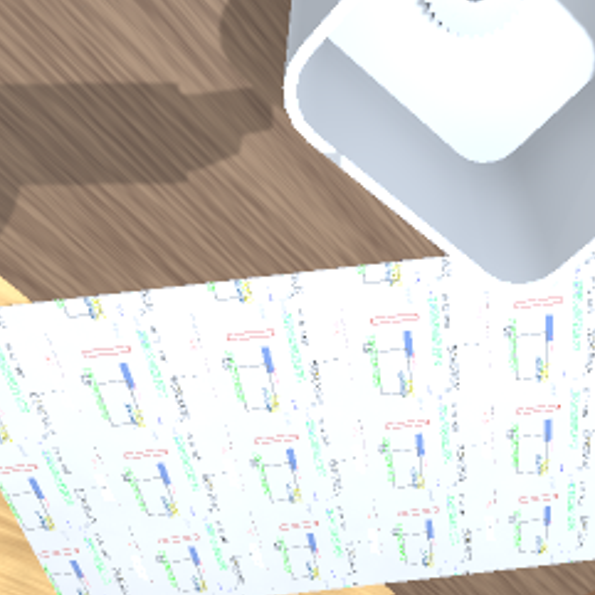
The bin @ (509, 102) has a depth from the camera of 0.33 m.
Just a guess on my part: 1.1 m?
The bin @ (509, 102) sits 0.33 m from the camera.
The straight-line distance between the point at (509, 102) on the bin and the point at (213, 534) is 0.27 m.
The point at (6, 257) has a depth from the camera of 0.38 m.
